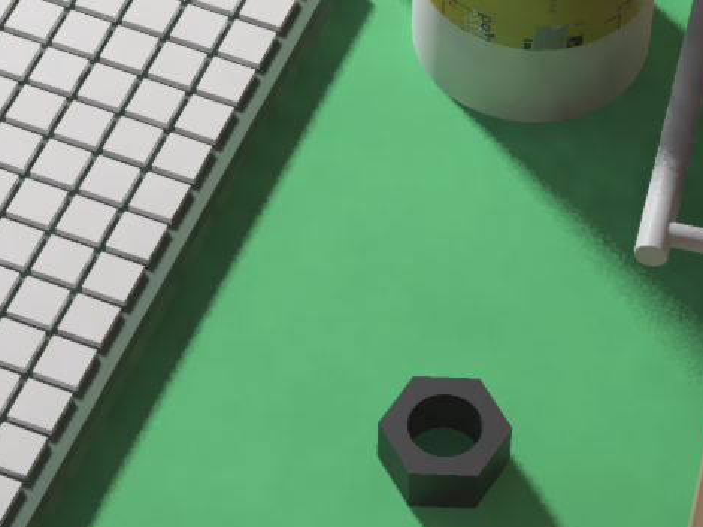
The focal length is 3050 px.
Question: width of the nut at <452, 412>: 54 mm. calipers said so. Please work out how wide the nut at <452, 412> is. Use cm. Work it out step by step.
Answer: Physical span ~ 5.4 cm (your figure)
So the width is 5.4 cm.
